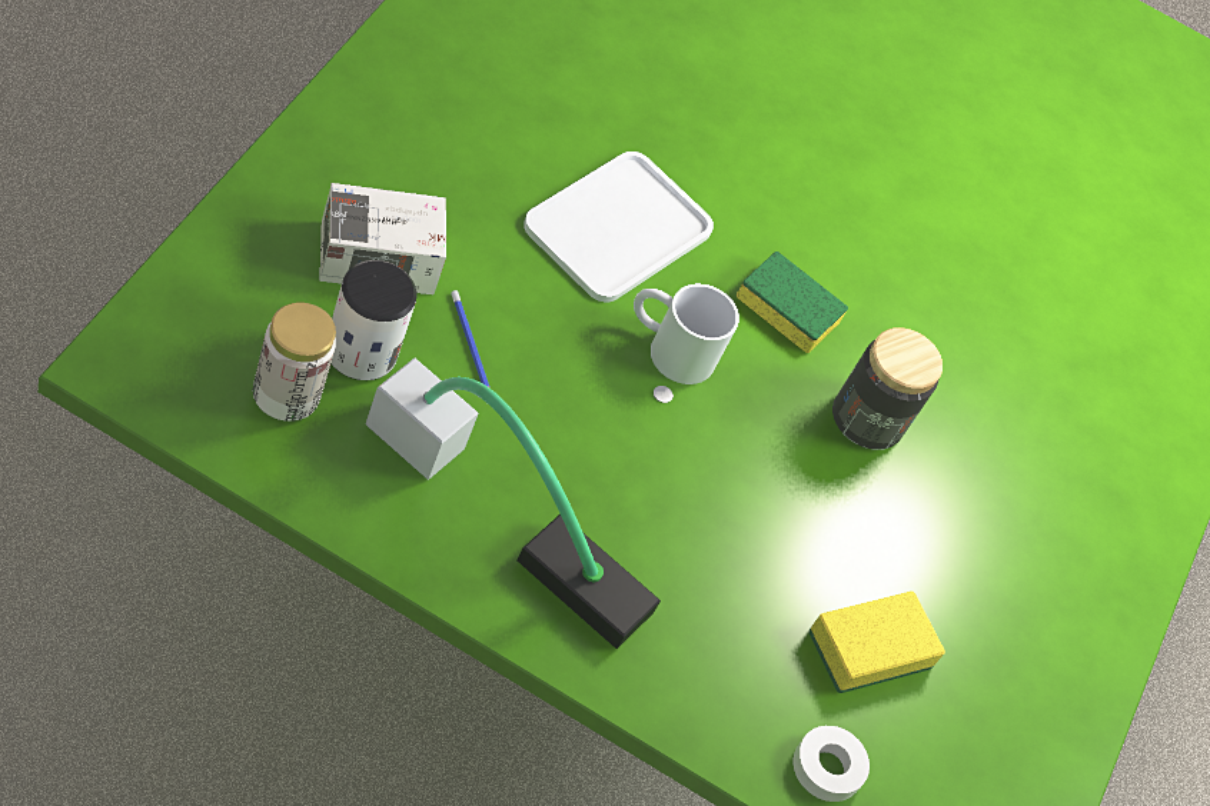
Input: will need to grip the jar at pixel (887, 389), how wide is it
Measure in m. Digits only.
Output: 0.08
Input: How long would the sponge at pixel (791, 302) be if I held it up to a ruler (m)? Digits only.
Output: 0.1
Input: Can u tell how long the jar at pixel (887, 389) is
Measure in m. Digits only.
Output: 0.13
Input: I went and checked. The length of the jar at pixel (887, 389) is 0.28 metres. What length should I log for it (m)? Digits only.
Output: 0.28
